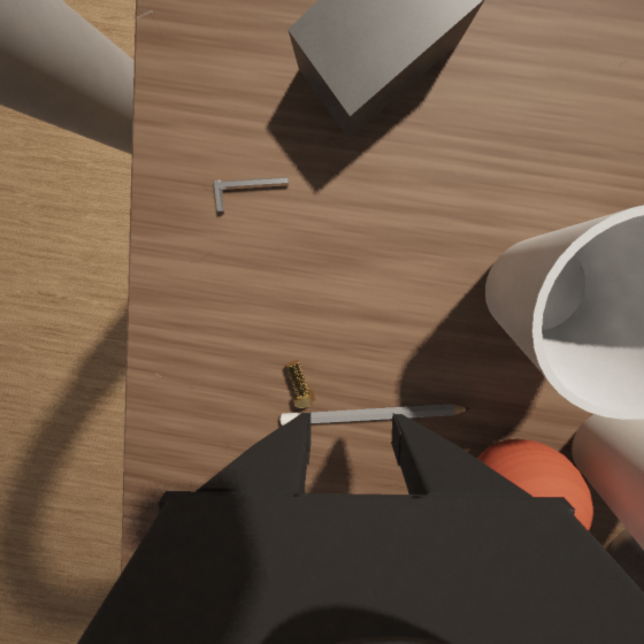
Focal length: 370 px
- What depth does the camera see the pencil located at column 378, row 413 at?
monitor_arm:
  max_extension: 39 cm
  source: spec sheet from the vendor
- 21.4 cm
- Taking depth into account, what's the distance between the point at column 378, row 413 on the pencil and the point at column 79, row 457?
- 132.1 cm
